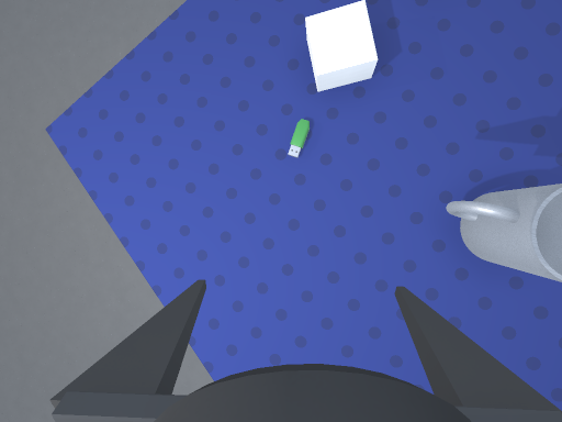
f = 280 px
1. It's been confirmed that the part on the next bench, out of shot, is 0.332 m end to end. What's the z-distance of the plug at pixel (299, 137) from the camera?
0.326 m
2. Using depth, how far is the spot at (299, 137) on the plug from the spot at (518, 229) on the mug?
0.22 m
